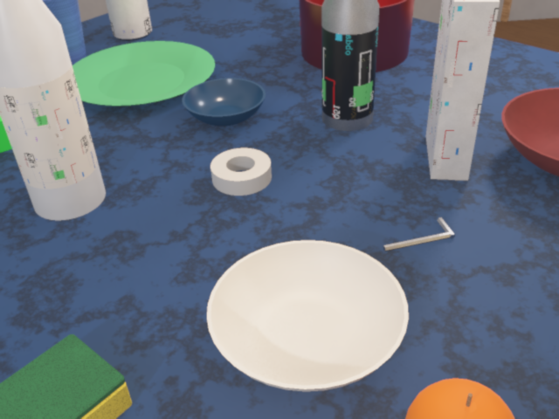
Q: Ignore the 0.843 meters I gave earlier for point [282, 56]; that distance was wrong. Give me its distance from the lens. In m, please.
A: 0.938
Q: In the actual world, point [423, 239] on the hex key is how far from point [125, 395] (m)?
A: 0.301
